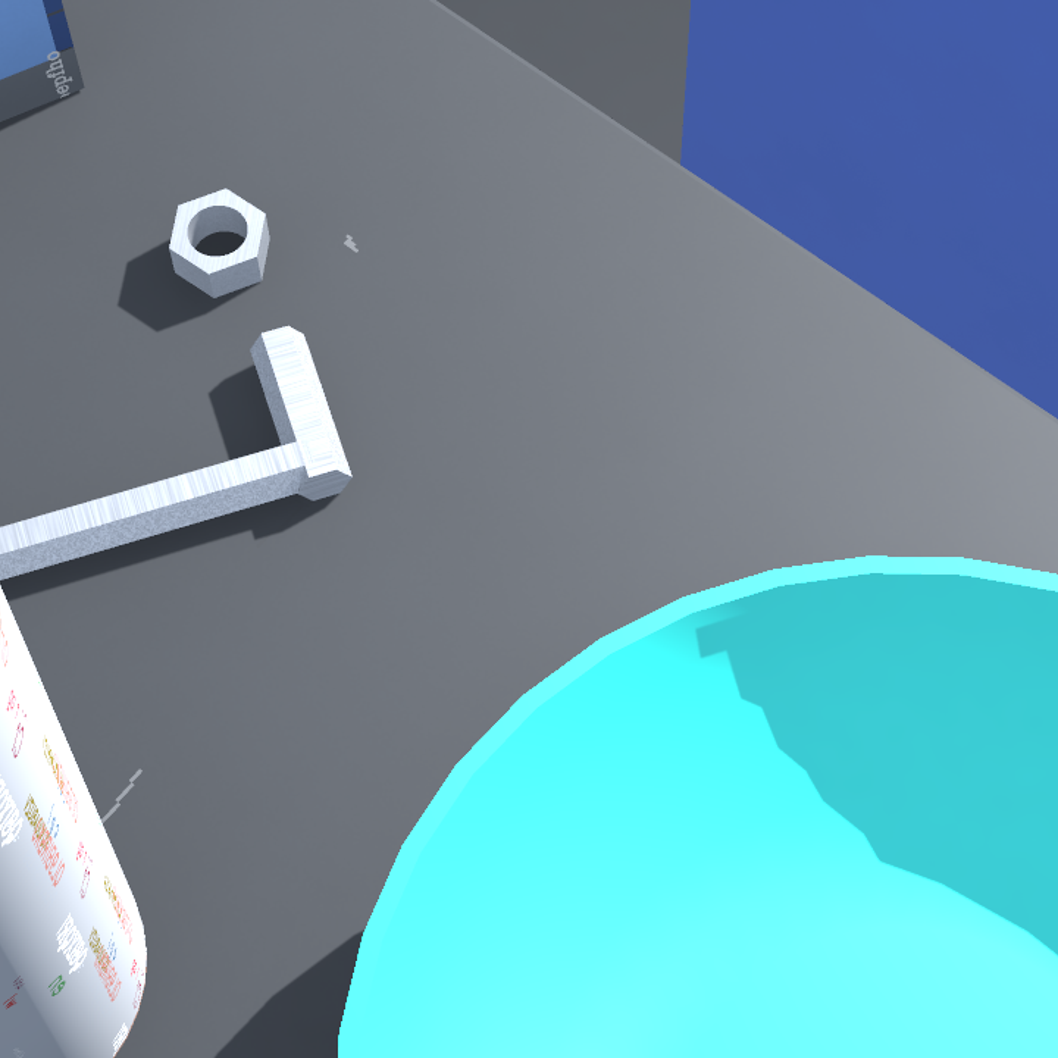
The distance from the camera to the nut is 497 mm.
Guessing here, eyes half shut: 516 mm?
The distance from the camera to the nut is 497 mm.
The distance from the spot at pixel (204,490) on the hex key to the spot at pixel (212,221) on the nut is 58 mm.
